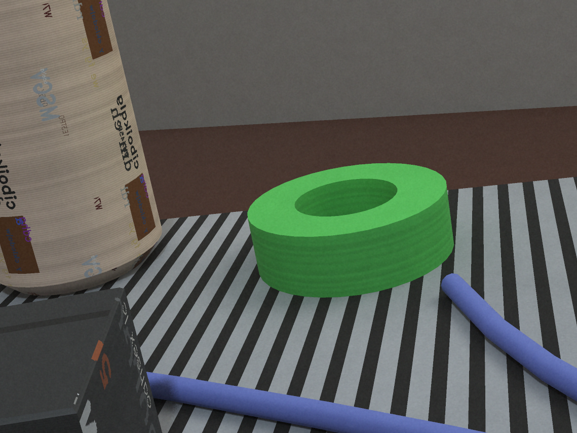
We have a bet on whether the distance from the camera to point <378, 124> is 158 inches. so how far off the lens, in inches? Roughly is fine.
Around 126 inches.
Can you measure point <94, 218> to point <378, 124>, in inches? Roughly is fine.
Somewhere around 116 inches.
